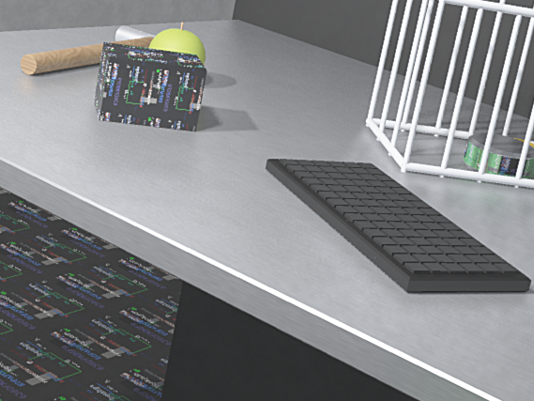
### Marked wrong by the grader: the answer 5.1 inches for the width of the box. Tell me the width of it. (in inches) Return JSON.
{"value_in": 4.6}

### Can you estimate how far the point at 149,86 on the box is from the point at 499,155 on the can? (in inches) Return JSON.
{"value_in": 16.4}

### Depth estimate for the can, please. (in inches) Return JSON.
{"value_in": 56.8}

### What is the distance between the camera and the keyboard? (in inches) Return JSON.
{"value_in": 45.8}

